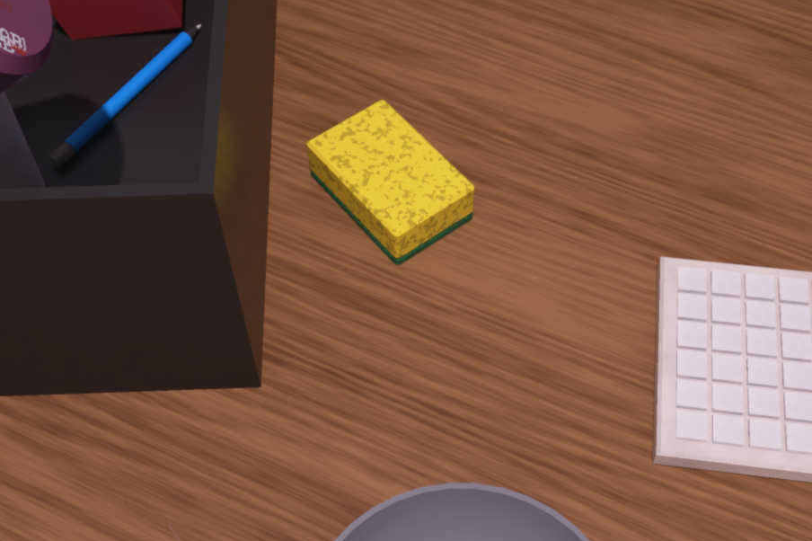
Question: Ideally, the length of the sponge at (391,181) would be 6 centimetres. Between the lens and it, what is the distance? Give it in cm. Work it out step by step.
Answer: Physical size ≈ 9.6 cm
Endpoints: (339, 124), (445, 236)
Size in the image = √((445 - 339)² + (236 - 124)²) = 154 px
Focal length ≈ 1110 px
Distance from the camera = focal length · physical size / size in the image = 1110 · 9.6 / 154 = 69.2 cm
